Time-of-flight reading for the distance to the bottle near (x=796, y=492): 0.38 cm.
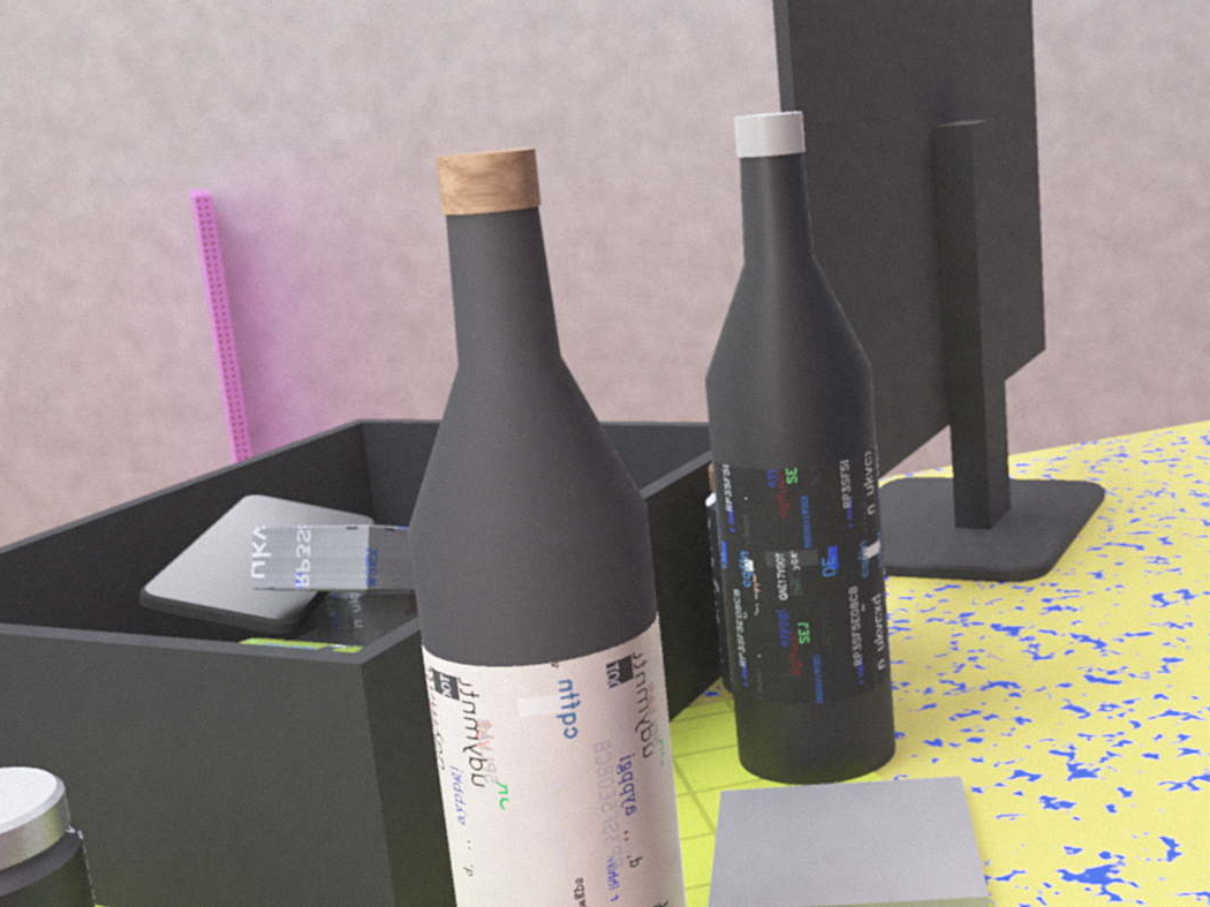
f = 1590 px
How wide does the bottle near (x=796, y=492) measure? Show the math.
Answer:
0.38 cm can't be right, so I'll go by the picture.
Depth ≈ 71.5 cm
Edge pixels: (711, 454), (875, 443)
Size in the image = √((875 − 711)² + (454 − 443)²) = 164 px
Real size = depth × size in the image / focal length = 71.5 × 164 / 1590 = 7.4 cm
